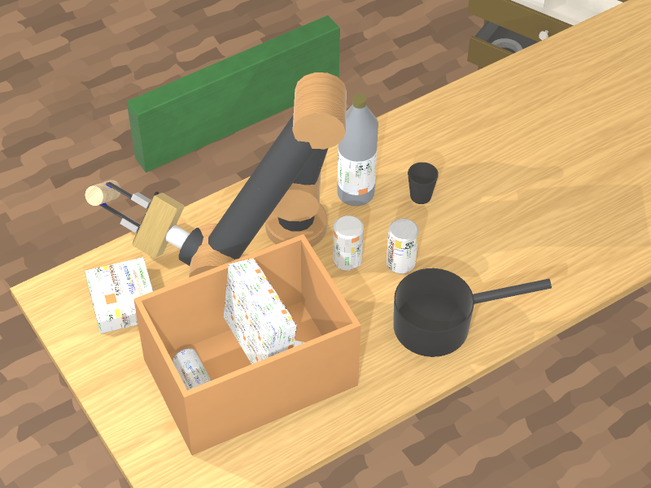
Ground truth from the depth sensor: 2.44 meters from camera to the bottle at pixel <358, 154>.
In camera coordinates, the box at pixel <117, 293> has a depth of 2.38 meters.
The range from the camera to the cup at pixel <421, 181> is 2.56 meters.
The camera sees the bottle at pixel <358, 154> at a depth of 2.44 meters.
